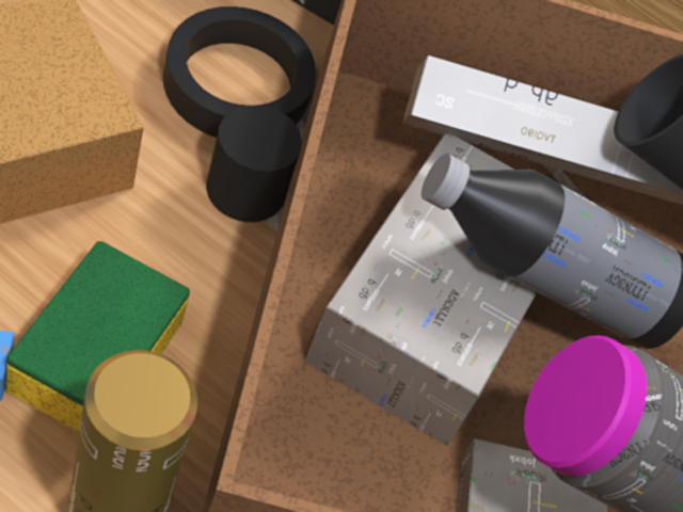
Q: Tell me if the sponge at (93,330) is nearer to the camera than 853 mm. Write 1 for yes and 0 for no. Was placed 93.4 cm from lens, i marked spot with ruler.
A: 0
